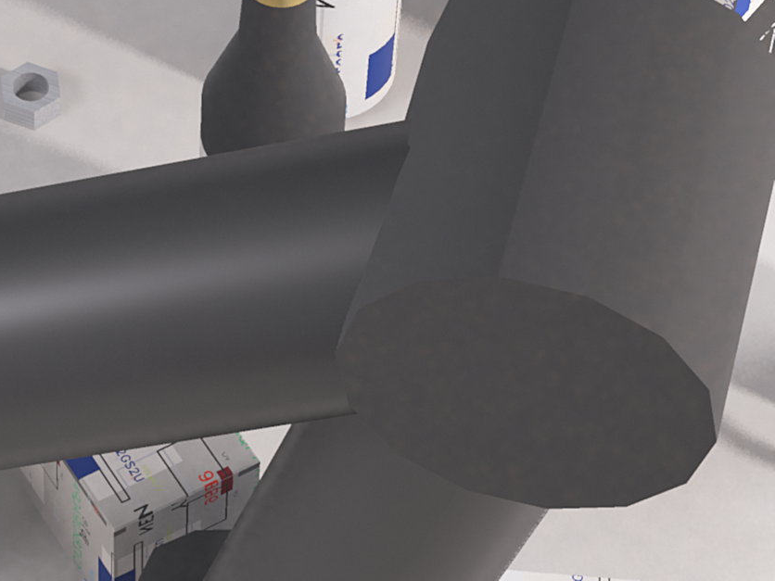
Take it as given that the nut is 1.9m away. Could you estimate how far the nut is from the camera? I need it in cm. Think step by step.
Distance = 190.0 cm (your figure)
No estimate is needed, so the answer is 190.0 cm.
